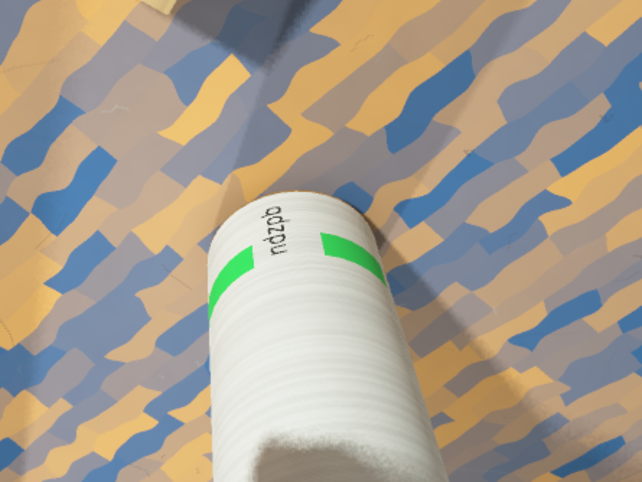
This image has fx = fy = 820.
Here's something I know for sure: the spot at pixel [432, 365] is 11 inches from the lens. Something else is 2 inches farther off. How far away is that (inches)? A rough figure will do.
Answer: 13 inches
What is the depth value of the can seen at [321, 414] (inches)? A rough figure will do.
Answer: 6 inches
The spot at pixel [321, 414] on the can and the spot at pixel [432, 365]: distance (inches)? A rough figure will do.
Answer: 5 inches
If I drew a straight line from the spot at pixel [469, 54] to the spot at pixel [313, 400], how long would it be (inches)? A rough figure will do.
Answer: 4 inches
